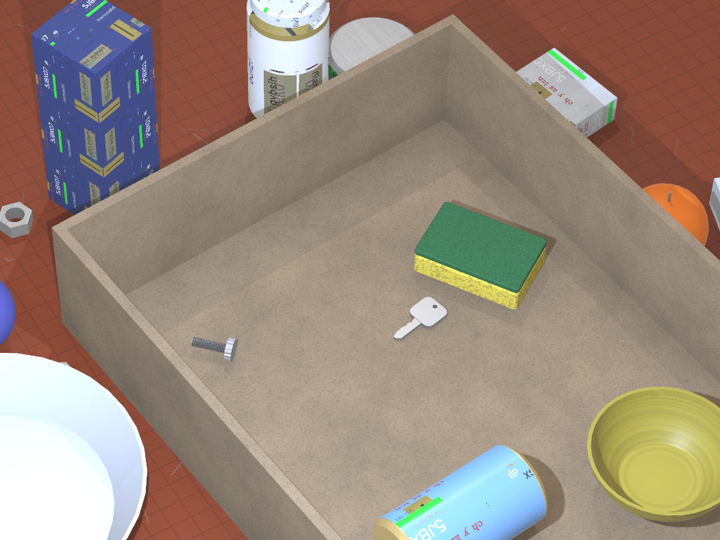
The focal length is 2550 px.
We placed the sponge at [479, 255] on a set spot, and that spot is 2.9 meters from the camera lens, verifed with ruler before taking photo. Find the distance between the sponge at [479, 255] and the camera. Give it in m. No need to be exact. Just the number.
2.9
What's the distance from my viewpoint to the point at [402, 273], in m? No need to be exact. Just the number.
2.9
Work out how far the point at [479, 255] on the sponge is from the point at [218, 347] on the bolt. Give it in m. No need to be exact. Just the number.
0.3
